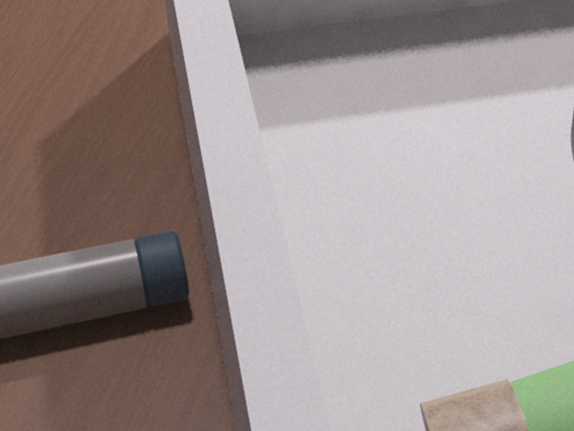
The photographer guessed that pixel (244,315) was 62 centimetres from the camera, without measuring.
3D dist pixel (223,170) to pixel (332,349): 8 centimetres
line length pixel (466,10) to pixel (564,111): 6 centimetres
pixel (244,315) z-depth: 22 centimetres
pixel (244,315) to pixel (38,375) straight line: 11 centimetres
